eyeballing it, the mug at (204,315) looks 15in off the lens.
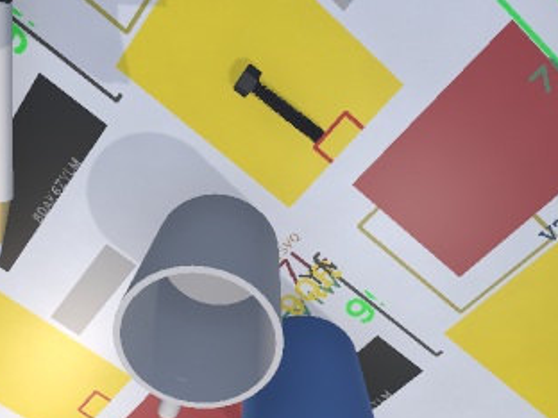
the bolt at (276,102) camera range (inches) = 9
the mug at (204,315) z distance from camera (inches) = 11
